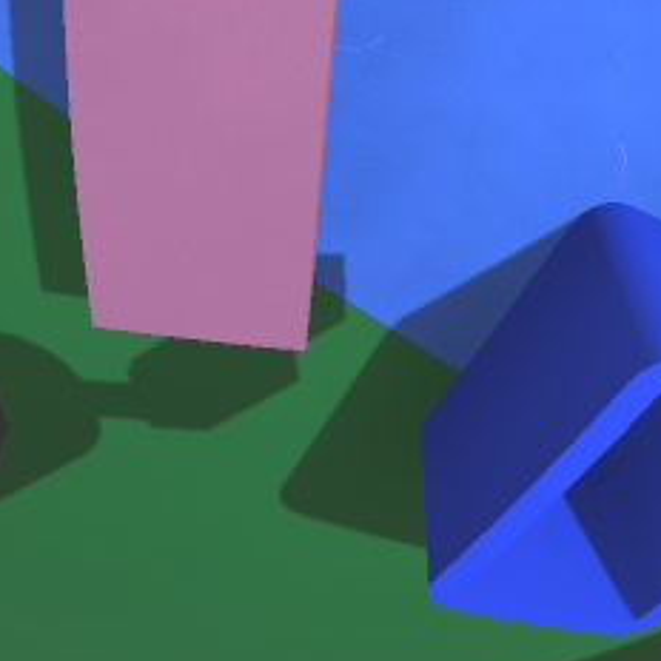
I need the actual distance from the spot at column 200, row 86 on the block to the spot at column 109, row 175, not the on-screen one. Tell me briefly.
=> Estimated: 2.4 centimetres.
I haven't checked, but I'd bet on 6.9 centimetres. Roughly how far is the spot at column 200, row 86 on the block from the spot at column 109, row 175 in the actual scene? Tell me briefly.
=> It comes to 2.4 centimetres.
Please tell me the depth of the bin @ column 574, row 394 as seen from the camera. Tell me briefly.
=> 15.1 centimetres or so.
